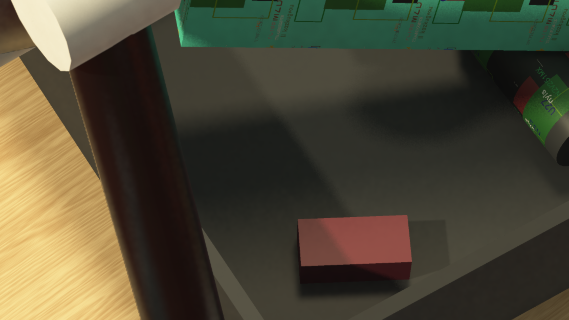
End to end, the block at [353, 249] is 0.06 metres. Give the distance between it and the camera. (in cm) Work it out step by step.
Physical span ≈ 6.0 cm (your figure)
Endpoints: (297, 251), (409, 247)
Span in the image = √((409 − 297)² + (251 − 247)²) = 112 px
Focal length ≈ 2350 px
Distance = focal length × physical span / span in the image = 2350 × 6.0 / 112 = 125.9 cm
